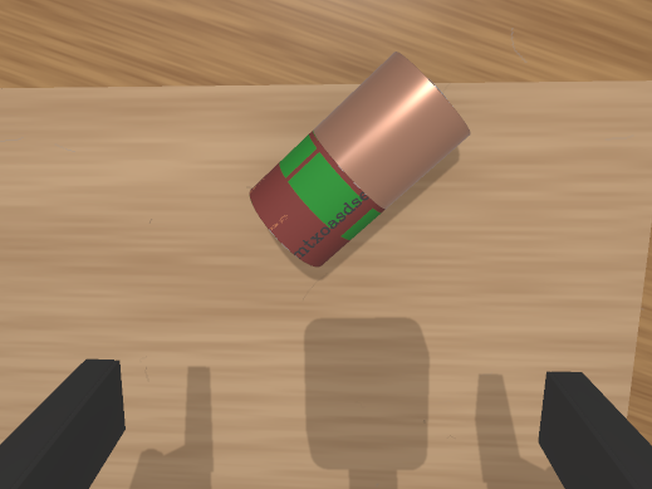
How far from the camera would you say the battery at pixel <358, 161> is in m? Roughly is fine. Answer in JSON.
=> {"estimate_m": 0.14}
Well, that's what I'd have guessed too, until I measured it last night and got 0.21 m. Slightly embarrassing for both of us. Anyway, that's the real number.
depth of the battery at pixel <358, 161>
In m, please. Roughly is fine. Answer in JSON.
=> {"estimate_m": 0.21}
